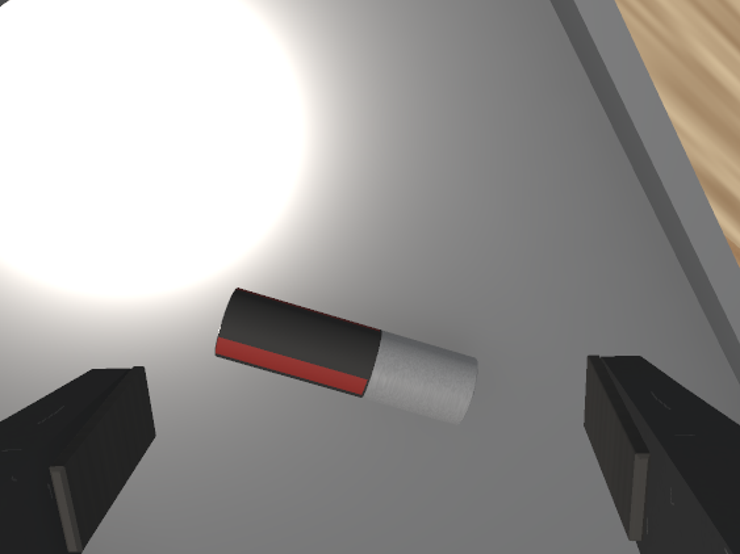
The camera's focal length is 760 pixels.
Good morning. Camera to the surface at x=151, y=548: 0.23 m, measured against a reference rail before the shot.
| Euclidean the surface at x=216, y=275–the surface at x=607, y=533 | 0.137 m |
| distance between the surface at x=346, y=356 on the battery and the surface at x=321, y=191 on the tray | 0.043 m |
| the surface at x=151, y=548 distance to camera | 0.23 m |
